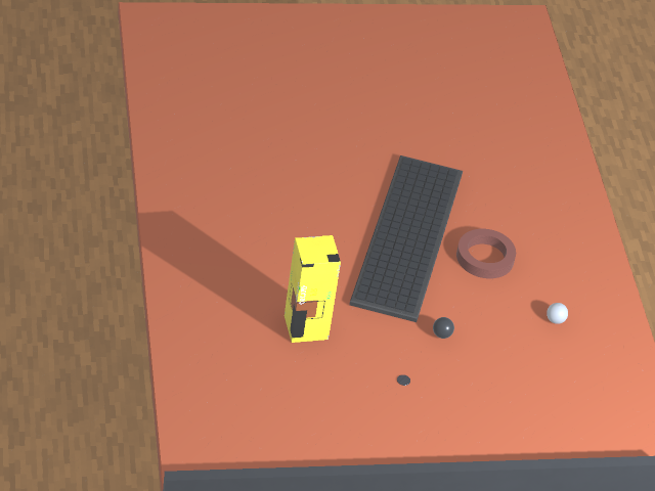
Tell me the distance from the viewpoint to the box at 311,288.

366 cm.

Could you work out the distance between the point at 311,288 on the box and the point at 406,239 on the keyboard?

They're about 36 cm apart.

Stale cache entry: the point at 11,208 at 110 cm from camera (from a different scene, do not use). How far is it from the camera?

It's about 490 cm away.

